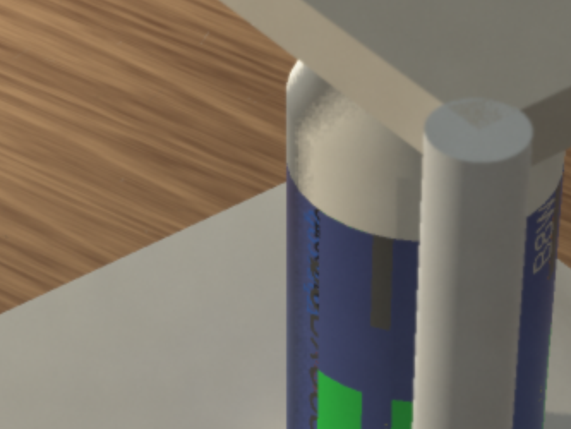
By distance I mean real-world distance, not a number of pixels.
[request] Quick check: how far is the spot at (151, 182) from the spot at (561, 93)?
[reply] 928 mm.
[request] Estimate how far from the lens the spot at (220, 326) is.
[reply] 824 mm.
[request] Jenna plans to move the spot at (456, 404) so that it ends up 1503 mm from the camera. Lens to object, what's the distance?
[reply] 454 mm.
